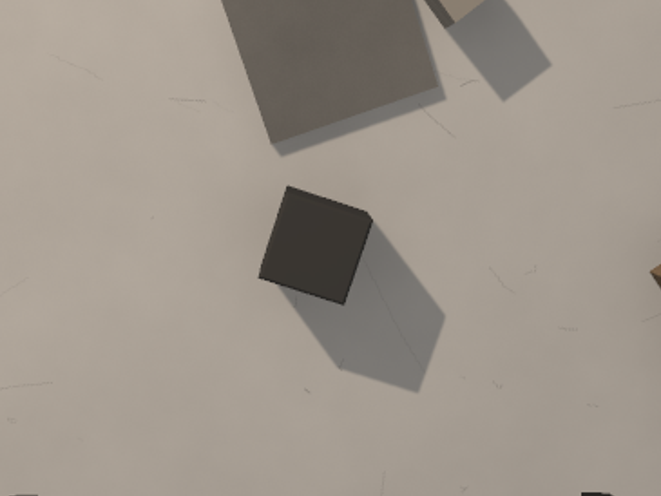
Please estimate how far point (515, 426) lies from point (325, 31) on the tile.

7.4 inches

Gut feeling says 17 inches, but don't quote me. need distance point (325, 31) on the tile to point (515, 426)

7.4 inches

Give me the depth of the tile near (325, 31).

14 inches

